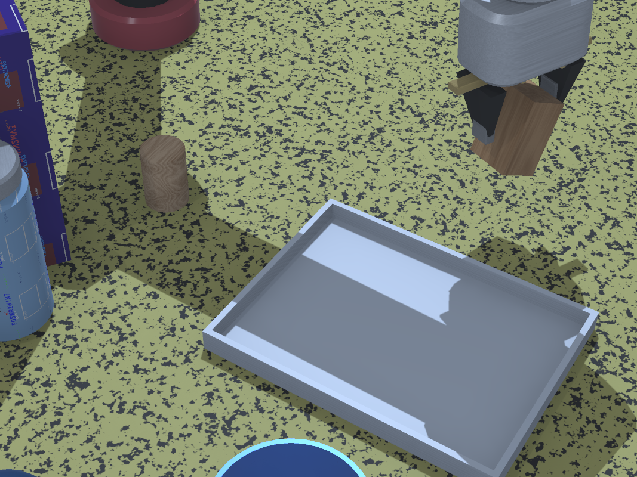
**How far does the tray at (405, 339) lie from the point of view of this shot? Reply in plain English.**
76.1cm.

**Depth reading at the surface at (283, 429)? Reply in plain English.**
The surface at (283, 429) sits about 70.8cm away.

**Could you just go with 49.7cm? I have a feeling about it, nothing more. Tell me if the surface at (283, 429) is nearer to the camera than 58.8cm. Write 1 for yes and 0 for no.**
0

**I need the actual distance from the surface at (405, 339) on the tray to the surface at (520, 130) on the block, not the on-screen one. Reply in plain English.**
Approximately 16.5cm.

